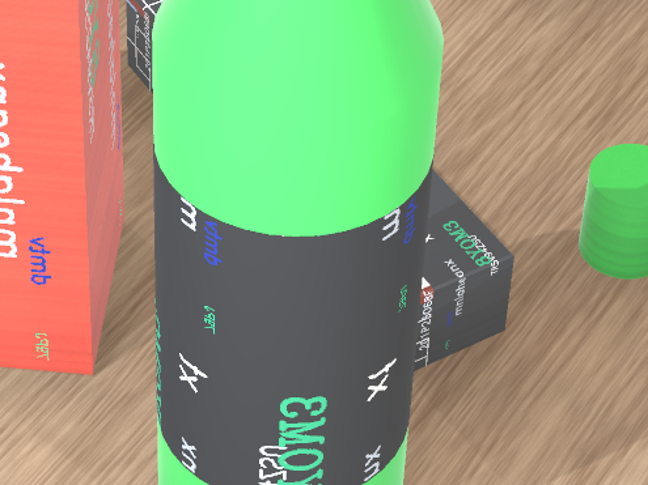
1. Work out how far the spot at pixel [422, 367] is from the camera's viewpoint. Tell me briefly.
Maybe 829 millimeters.
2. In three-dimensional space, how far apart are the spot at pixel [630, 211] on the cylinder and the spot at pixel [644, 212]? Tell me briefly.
I get 5 millimeters.
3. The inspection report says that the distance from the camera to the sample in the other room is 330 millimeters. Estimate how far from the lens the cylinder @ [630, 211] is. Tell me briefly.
Depth: 839 millimeters.
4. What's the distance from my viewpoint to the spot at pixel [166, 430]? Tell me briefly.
It's roughly 746 millimeters from the lens.
